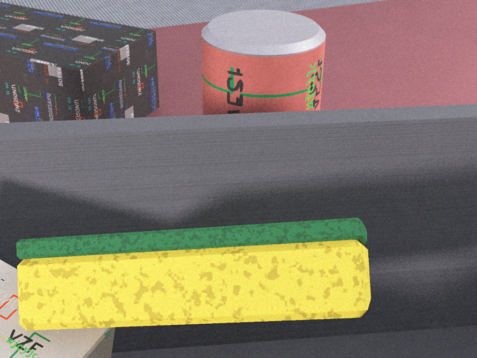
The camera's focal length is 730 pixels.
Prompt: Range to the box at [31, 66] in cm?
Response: Roughly 51.2 centimeters.

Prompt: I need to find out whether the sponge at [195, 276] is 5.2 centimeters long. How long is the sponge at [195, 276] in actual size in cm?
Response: Roughly 10.4 centimeters.

